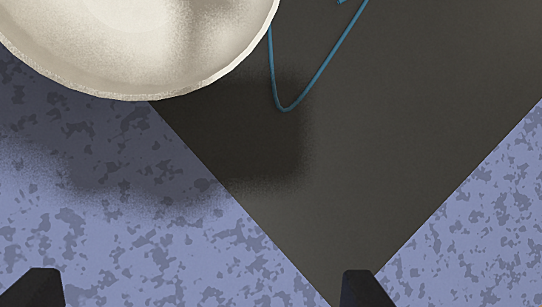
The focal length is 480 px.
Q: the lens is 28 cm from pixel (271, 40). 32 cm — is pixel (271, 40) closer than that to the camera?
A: yep
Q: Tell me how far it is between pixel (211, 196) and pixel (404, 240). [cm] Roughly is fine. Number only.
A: 13
